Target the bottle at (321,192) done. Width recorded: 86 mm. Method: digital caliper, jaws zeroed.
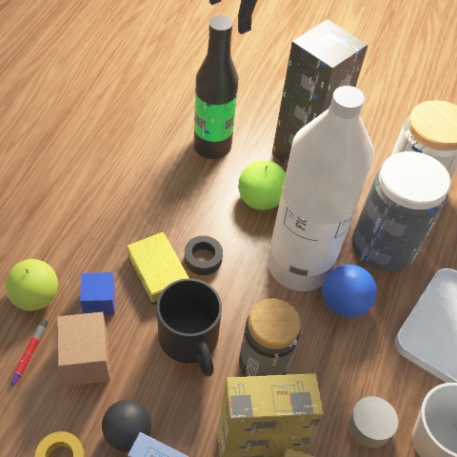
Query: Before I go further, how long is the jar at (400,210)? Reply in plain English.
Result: It's 166 mm long.
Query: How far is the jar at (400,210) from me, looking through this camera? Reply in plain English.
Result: That's 782 mm.
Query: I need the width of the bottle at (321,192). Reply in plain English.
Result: The answer is 86 mm.
